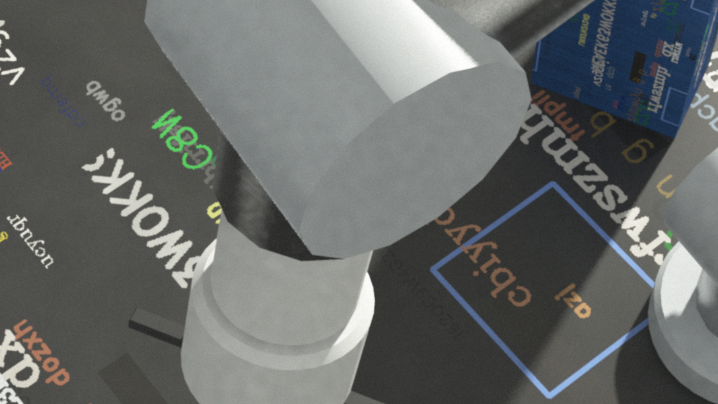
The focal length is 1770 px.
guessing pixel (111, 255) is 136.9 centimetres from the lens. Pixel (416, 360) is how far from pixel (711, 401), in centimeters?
They're about 19.1 centimetres apart.
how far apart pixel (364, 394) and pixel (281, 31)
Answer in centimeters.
My estimate is 58.9 centimetres.
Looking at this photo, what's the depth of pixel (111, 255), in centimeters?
The camera is 119 centimetres from pixel (111, 255).
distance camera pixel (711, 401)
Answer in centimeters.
Depth: 113 centimetres.
